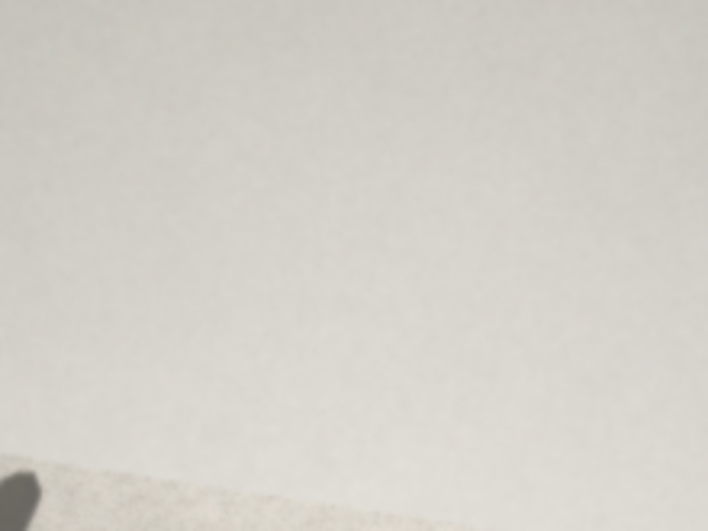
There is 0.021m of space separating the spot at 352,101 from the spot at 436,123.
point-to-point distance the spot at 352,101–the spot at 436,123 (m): 0.021
